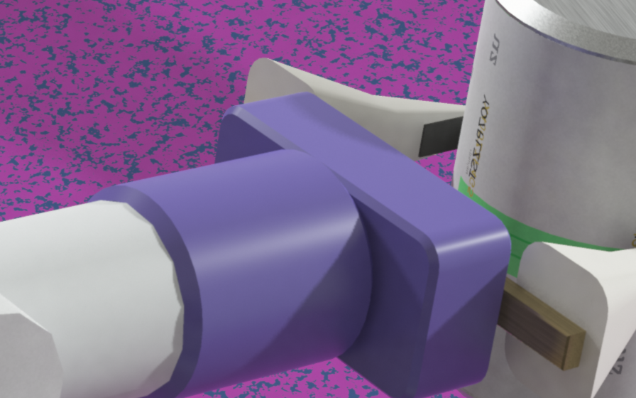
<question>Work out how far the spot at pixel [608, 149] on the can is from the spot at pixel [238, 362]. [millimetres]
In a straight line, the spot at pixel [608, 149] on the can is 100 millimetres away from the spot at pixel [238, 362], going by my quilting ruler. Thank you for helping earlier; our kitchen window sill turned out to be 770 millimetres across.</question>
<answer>100 millimetres</answer>
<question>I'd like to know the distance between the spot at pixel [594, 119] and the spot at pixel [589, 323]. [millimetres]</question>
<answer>about 53 millimetres</answer>
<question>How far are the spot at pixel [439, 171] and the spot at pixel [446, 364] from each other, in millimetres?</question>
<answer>about 1685 millimetres</answer>
